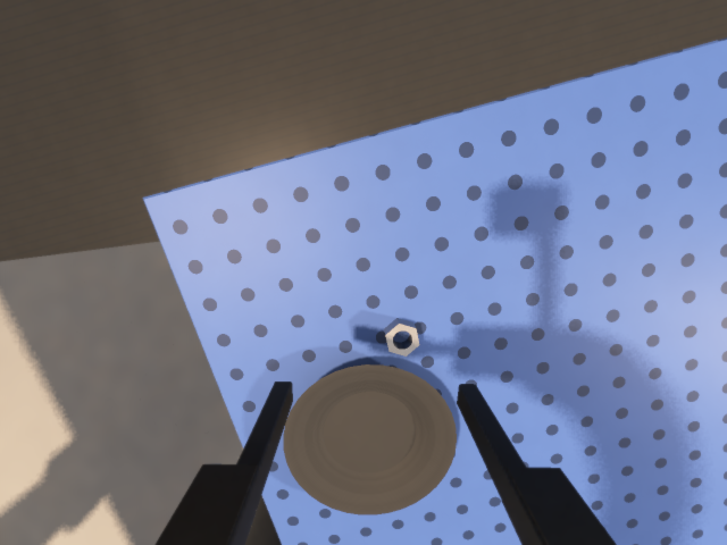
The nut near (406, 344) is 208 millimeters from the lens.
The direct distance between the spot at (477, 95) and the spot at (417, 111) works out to 190 millimeters.
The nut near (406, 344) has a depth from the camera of 208 millimeters.
